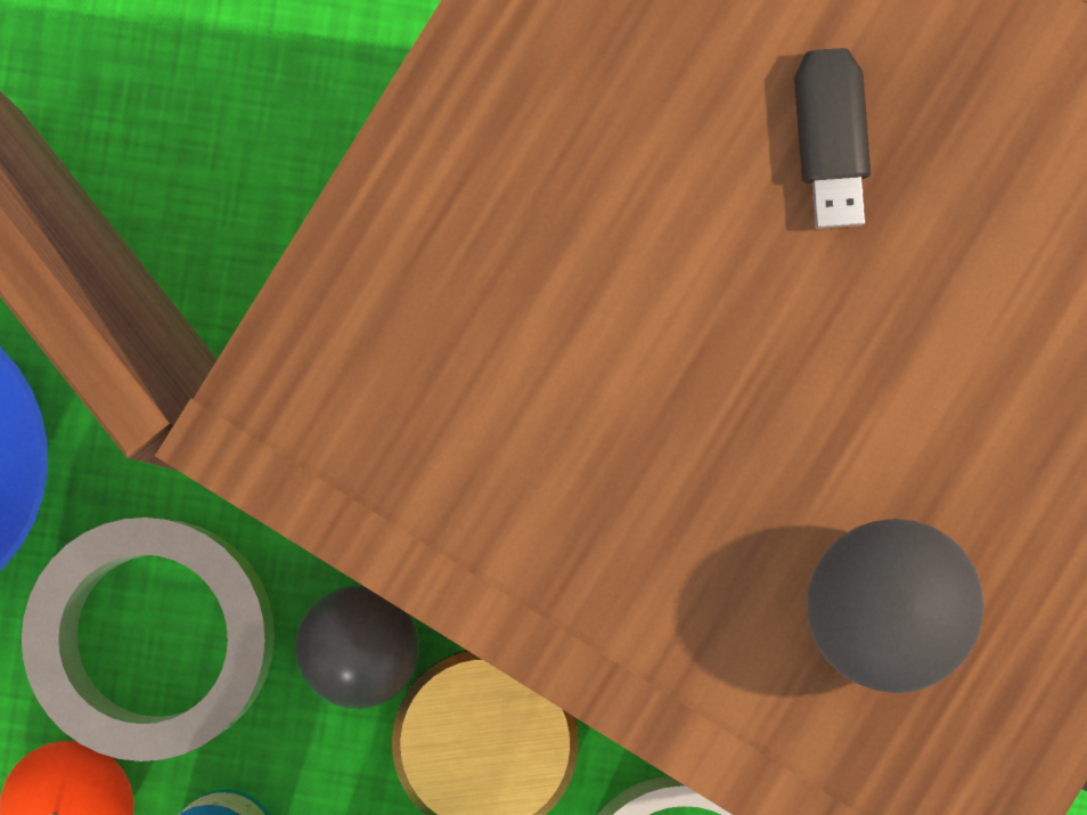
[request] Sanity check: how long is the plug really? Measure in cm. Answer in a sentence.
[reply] The true length of the plug, not its pixel size, is 4.5 cm.
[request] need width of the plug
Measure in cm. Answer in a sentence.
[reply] The width across the plug works out to 1.7 cm.
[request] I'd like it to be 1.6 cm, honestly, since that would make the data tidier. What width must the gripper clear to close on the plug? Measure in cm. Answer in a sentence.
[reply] The plug measures 1.7 cm across.
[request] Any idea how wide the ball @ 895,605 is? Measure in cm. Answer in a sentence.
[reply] In reality, the ball @ 895,605 is 4.2 cm wide.
